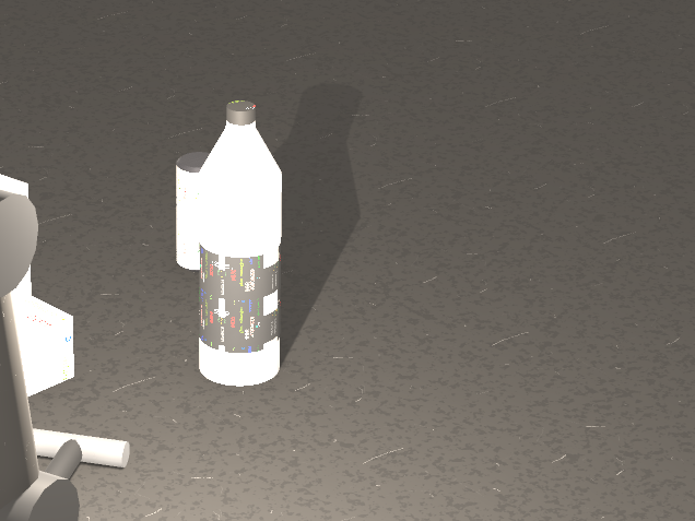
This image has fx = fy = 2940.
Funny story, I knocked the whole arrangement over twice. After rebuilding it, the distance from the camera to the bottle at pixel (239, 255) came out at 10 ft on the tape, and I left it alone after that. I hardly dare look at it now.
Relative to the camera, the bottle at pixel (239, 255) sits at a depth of 10 ft.
